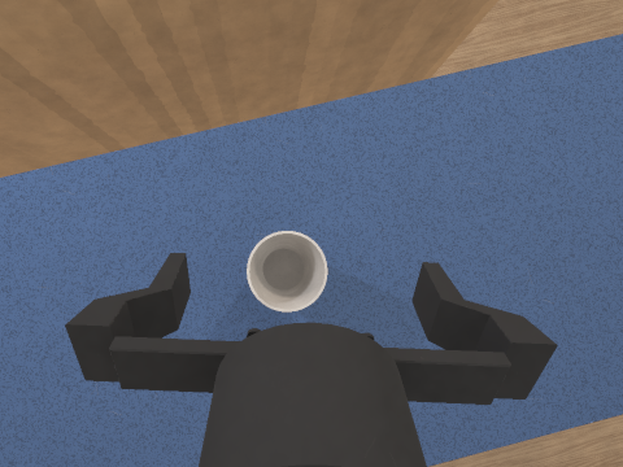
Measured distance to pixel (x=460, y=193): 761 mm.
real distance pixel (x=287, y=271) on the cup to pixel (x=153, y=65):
850 mm.
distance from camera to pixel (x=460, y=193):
761 mm.
